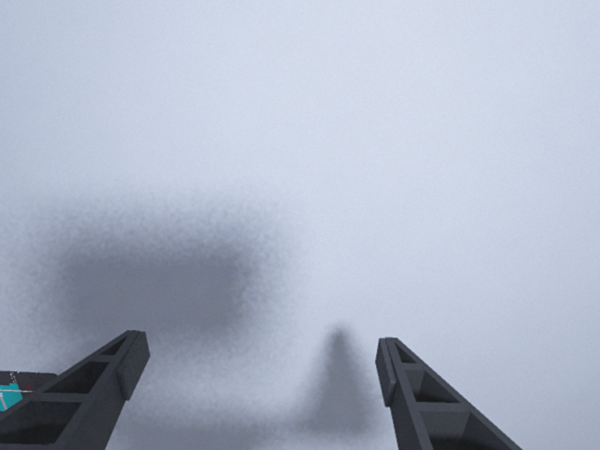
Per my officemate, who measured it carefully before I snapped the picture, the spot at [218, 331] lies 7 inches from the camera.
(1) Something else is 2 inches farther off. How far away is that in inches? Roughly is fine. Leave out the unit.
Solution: 9
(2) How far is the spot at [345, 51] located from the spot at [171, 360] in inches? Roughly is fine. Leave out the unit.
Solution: 6
